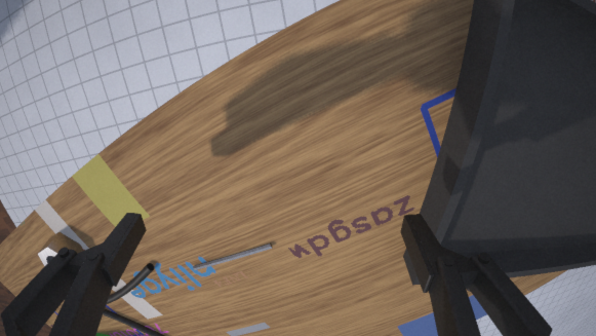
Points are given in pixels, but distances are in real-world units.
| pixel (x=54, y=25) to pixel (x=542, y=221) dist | 12 in. |
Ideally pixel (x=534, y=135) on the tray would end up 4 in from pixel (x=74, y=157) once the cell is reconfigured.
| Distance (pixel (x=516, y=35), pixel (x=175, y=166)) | 7 in. |
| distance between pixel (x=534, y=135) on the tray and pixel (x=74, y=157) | 10 in. |
